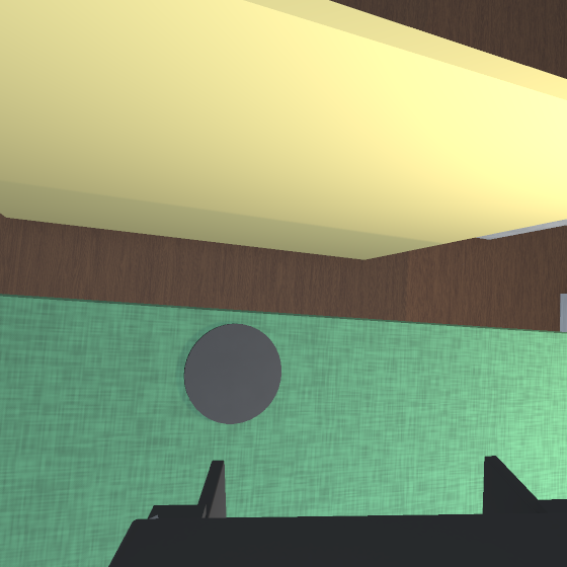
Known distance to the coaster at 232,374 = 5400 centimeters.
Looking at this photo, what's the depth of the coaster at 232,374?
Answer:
Roughly 40 centimeters. The 5400 centimeters figure must have the wrong number or unit.
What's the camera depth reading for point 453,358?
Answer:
49 centimeters.
